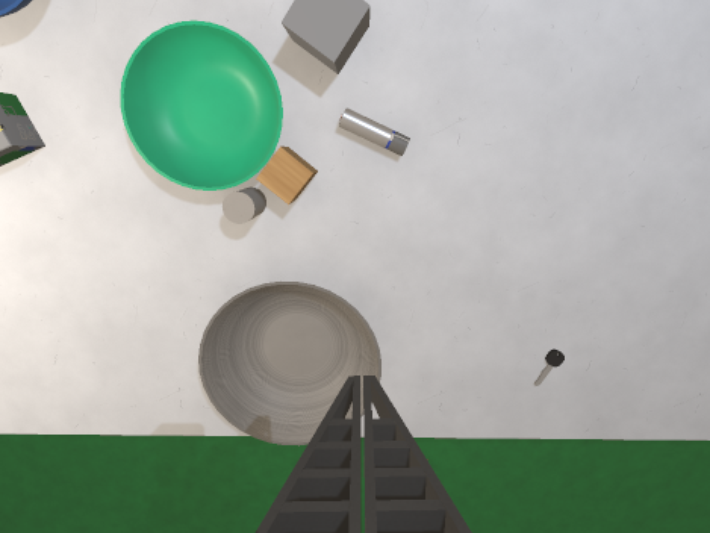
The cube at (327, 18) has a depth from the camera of 281 millimetres.
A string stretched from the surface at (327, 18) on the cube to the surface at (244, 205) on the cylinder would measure 165 millimetres.
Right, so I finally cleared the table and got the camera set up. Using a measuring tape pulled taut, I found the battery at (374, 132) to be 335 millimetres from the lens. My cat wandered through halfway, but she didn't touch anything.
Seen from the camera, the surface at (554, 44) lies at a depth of 325 millimetres.
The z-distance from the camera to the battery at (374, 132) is 335 millimetres.
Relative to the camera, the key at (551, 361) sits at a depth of 416 millimetres.
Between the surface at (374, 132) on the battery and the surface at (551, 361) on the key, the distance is 309 millimetres.
